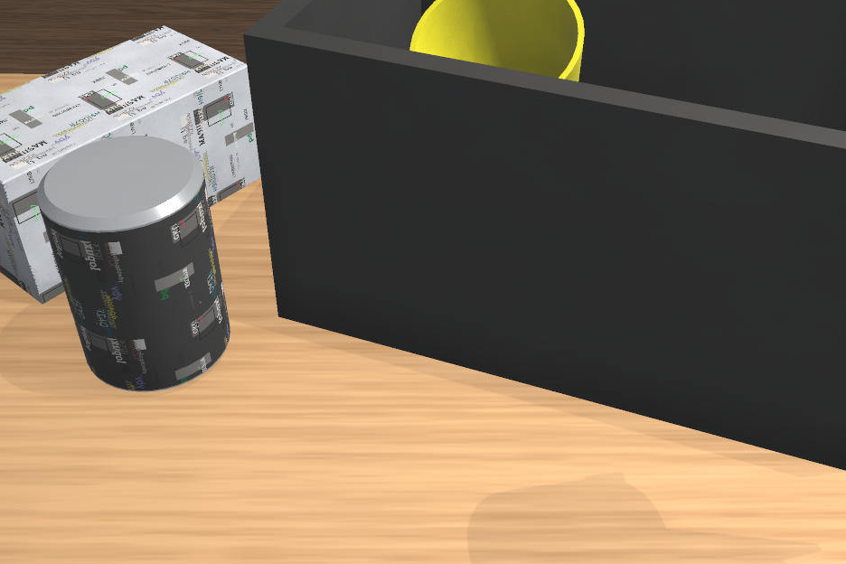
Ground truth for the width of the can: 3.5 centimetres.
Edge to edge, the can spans 3.5 centimetres.
